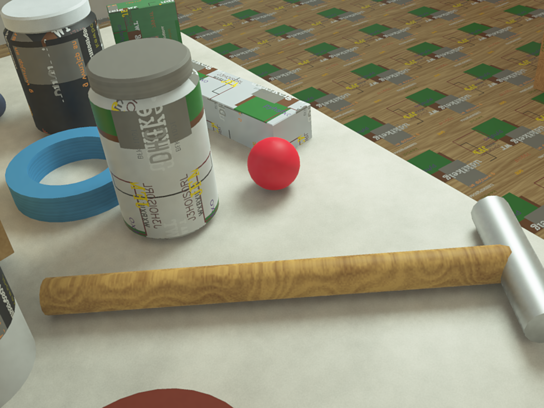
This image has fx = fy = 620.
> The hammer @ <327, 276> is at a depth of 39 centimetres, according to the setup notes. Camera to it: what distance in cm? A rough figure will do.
The camera is separated from the hammer @ <327, 276> by 39 centimetres.
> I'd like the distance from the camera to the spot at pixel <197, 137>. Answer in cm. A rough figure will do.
Seen from the camera, the spot at pixel <197, 137> lies at a depth of 43 centimetres.
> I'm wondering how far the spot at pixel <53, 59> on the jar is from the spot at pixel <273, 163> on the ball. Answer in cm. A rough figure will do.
A straight line from the spot at pixel <273, 163> on the ball to the spot at pixel <53, 59> on the jar would be 23 centimetres long.
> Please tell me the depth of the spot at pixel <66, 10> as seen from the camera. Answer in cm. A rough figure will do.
The spot at pixel <66, 10> sits 54 centimetres from the camera.
